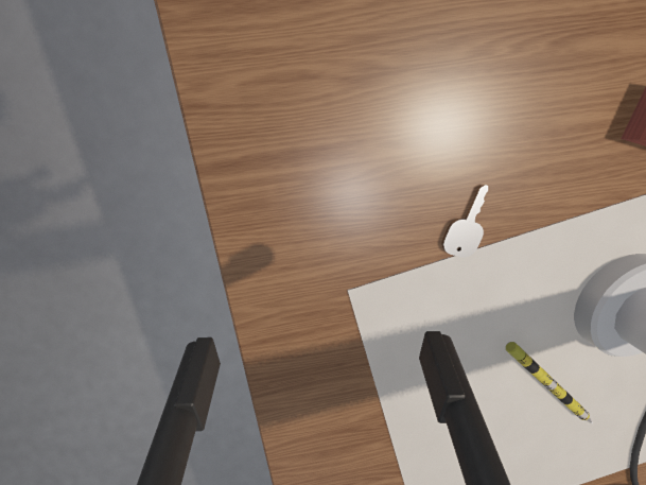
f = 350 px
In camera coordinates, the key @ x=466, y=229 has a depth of 26 cm.
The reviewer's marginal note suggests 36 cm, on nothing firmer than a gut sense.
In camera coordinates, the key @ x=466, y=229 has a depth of 26 cm.
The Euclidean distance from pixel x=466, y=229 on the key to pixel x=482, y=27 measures 13 cm.
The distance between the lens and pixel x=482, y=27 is 22 cm.
